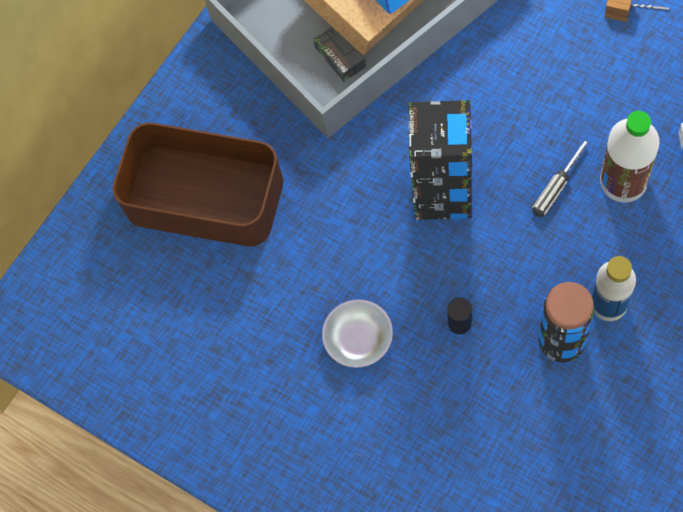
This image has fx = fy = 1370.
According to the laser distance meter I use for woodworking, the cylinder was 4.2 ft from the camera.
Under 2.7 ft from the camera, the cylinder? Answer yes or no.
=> No
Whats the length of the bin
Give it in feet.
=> 0.5
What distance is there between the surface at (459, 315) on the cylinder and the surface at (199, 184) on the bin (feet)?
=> 1
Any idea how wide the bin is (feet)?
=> 0.3
